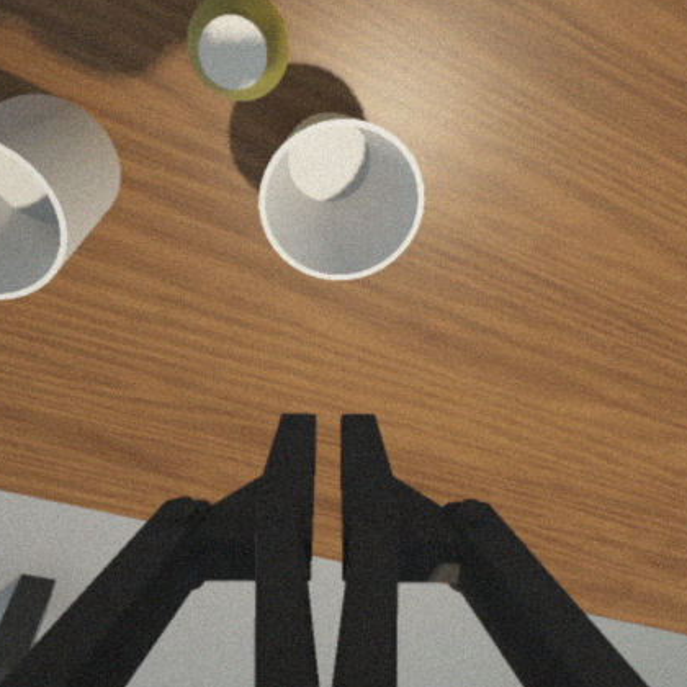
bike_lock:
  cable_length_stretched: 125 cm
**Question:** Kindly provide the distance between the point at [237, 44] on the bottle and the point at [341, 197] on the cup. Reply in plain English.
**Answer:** I'd say 16 cm.

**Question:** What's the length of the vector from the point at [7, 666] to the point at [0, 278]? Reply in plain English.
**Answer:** I'd say 154 cm.

